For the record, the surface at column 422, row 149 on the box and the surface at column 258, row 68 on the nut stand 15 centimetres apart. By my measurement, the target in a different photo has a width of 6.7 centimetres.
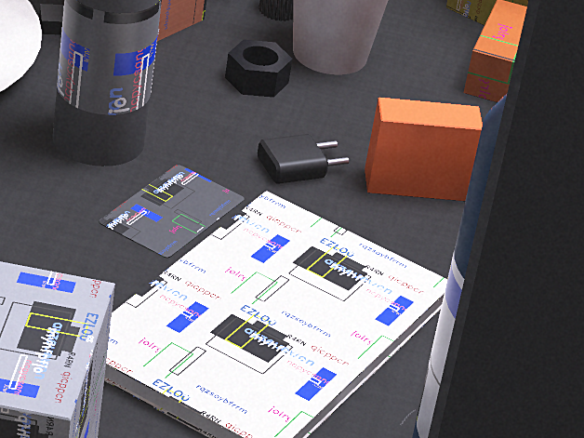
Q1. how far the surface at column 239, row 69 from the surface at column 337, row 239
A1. 19.2 centimetres.

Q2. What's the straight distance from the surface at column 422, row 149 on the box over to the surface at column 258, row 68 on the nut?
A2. 15 centimetres.

